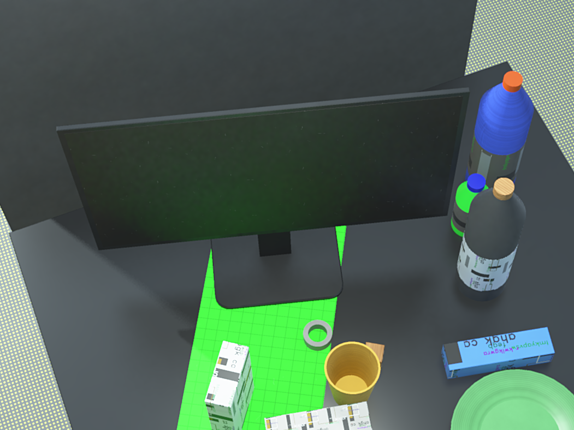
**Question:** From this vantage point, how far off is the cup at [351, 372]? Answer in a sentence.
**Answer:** It's about 6.5 feet away.

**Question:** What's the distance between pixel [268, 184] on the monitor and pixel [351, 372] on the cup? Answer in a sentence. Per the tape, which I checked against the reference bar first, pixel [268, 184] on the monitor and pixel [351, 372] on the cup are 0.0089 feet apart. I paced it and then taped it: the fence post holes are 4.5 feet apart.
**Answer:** It looks closer to 1.2 feet, so I'd double-check that 0.0089 feet.

